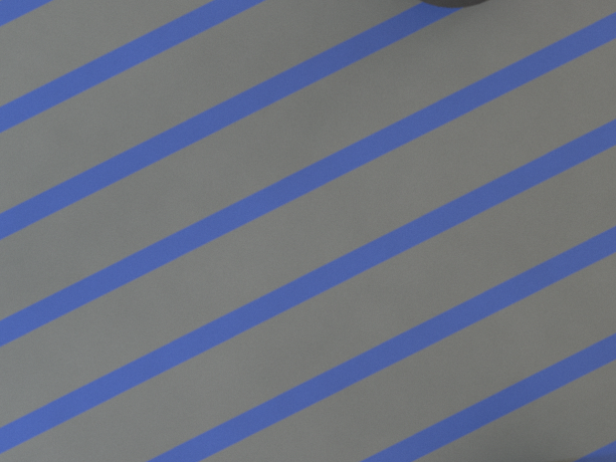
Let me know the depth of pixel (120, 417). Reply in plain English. Seen from the camera, pixel (120, 417) lies at a depth of 75.2cm.
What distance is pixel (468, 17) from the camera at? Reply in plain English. In camera coordinates, pixel (468, 17) has a depth of 74cm.
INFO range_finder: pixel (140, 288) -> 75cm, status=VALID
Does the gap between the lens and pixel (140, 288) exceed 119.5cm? No
